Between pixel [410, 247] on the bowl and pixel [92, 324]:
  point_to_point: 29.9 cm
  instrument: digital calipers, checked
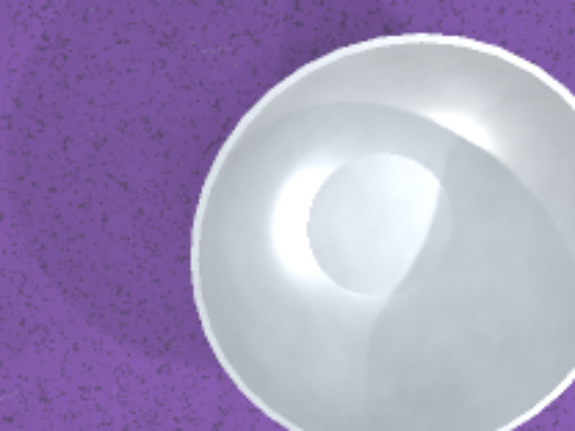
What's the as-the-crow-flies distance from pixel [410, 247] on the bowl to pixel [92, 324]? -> 29.9 cm
